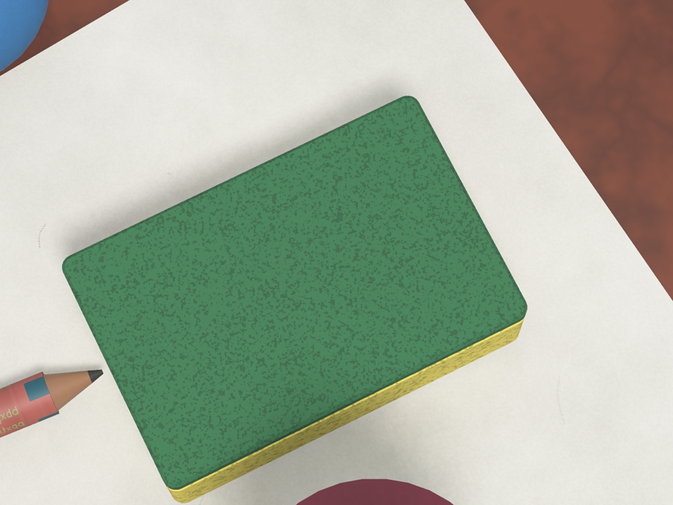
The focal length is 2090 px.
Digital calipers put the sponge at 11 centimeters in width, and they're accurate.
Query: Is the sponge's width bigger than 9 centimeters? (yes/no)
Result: yes
